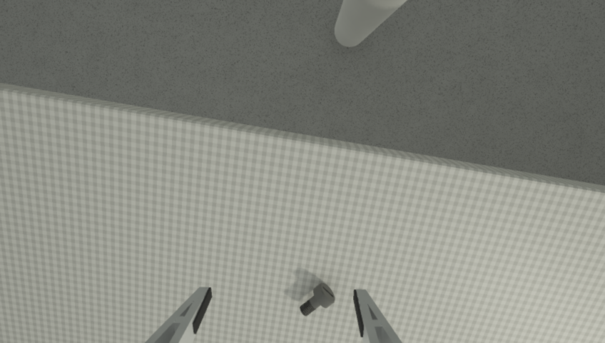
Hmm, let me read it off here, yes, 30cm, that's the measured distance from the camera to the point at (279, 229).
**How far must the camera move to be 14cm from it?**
16cm

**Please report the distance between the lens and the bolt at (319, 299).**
29.5cm

